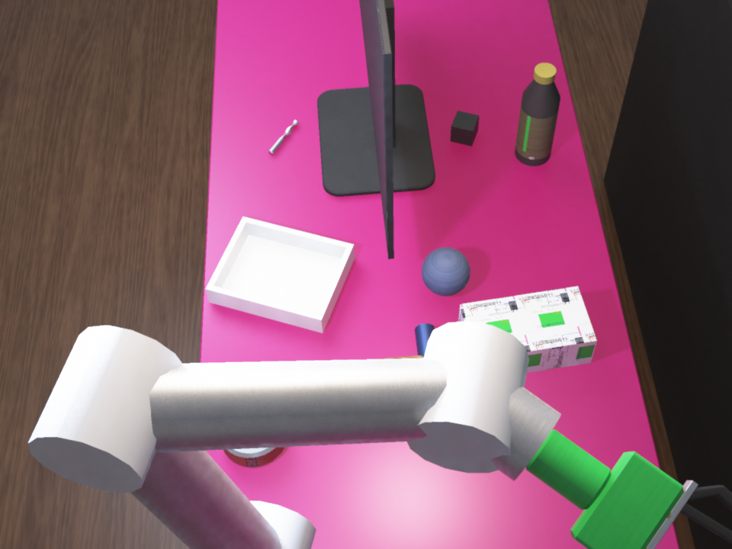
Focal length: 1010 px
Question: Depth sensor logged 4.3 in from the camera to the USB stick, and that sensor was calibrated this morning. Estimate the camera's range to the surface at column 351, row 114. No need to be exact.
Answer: 63 in.

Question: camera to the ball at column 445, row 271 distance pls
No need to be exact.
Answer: 53 in.

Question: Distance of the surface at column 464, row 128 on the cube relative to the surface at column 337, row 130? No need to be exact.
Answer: 8 in.

